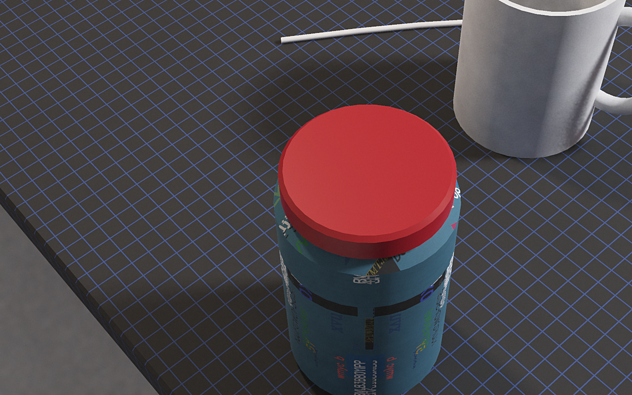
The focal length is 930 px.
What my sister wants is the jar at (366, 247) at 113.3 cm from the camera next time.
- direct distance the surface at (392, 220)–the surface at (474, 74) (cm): 19.7
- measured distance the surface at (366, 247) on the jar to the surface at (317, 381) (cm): 12.5
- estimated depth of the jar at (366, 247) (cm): 35.9
